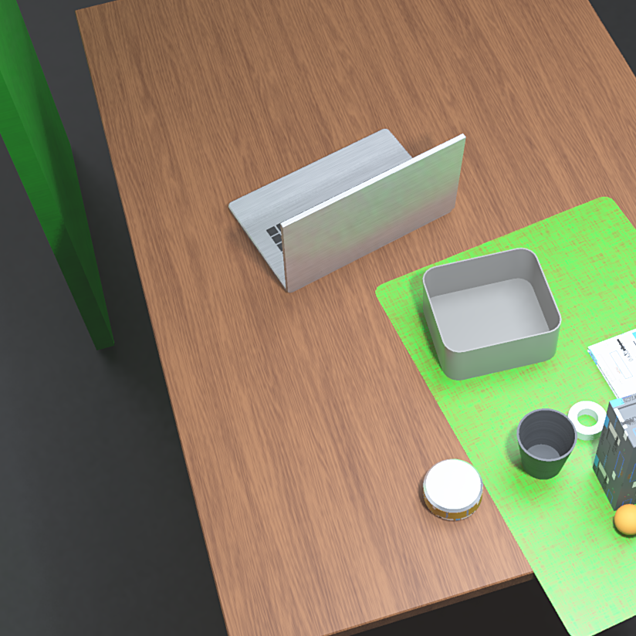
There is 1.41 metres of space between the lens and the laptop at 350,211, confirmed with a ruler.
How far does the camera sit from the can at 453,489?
That's 1.3 metres.
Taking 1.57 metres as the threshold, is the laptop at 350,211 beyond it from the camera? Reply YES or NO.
NO
